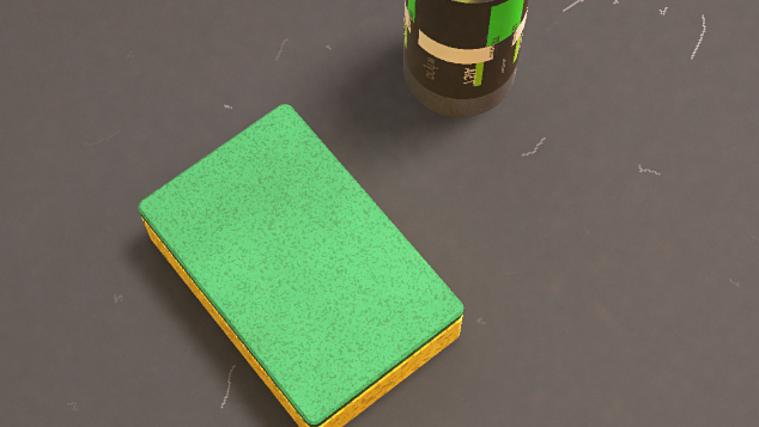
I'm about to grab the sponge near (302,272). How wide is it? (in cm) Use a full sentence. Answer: The sponge near (302,272) has a width of 7 cm.
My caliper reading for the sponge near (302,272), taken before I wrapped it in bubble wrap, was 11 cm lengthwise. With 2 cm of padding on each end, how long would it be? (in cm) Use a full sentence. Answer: That comes to 15 cm.
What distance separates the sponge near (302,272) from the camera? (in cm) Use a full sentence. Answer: The depth at the sponge near (302,272) is 49.4 cm.
